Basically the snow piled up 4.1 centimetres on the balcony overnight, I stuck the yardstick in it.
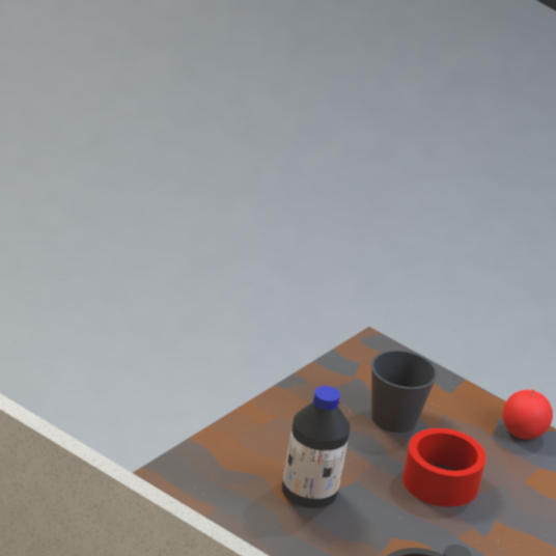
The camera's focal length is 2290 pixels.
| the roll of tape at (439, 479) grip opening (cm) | 9 |
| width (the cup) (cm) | 7 |
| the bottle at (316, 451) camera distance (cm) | 269 |
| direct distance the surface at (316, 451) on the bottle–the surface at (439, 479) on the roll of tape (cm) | 17 |
